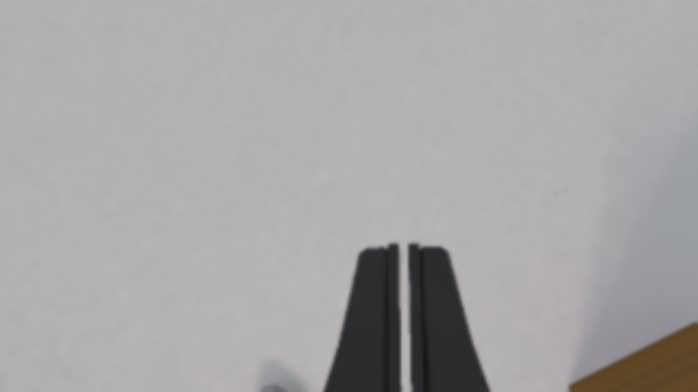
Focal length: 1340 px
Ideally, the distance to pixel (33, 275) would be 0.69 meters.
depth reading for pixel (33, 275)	0.241 meters
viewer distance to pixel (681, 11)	0.195 meters
